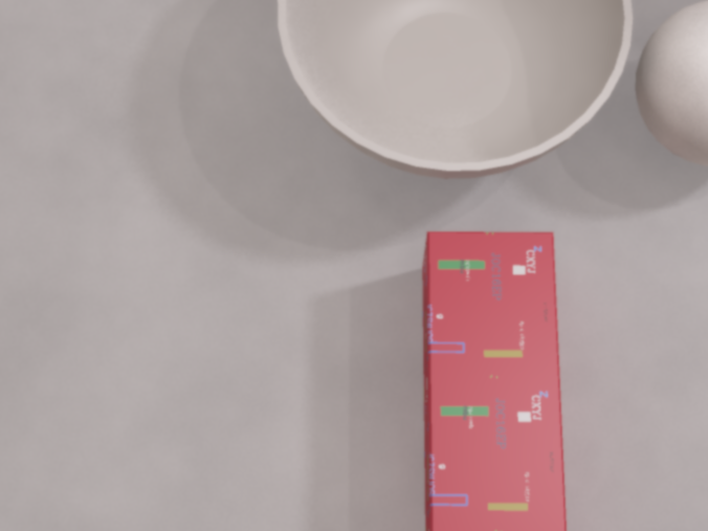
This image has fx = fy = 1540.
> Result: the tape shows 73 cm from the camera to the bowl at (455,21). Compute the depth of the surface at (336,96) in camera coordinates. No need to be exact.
about 70 cm
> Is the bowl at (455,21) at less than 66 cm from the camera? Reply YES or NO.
NO
